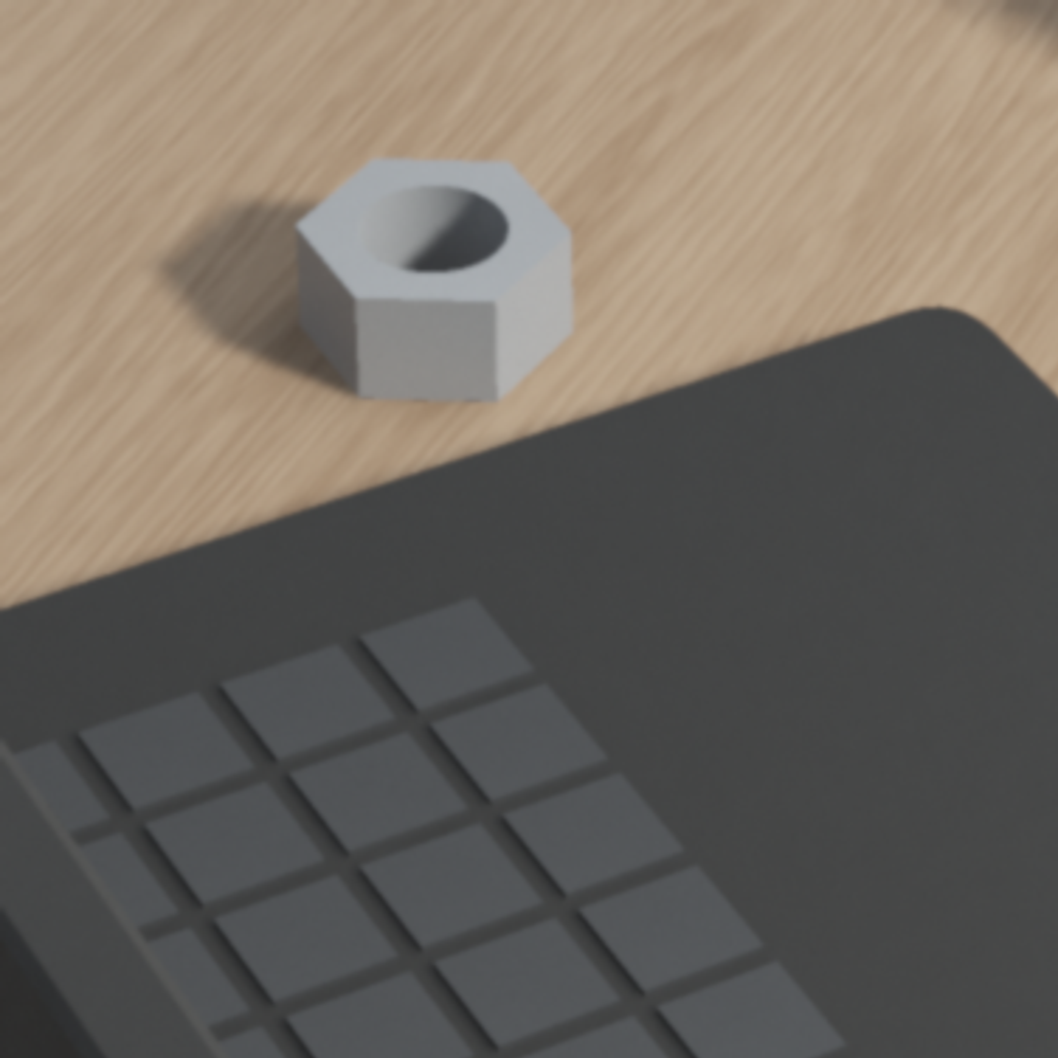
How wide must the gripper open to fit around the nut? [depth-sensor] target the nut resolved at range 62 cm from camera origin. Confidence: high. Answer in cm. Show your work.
Distance = 62.0 cm (from the question)
Edges: (299, 279), (569, 279)
Apparent size = 569 − 299 = 270 px
Focal length ≈ 5650 px
True size = distance × apparent size / focal length = 62.0 × 270 / 5650 = 3.0 cm
